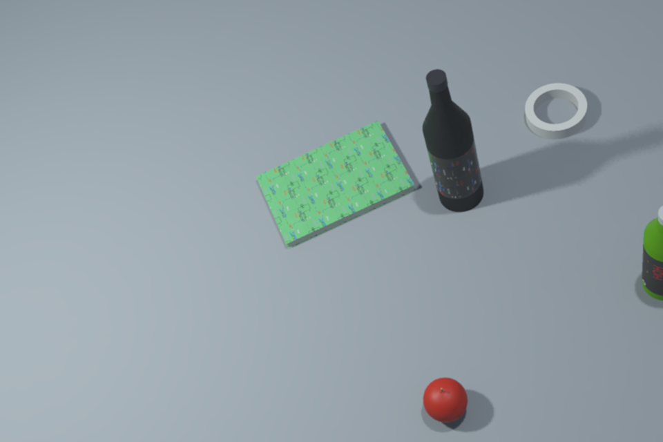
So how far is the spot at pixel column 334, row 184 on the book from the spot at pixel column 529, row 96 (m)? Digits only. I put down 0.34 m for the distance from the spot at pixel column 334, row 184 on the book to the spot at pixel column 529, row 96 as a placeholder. 0.37
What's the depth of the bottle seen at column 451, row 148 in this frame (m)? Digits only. 1.58
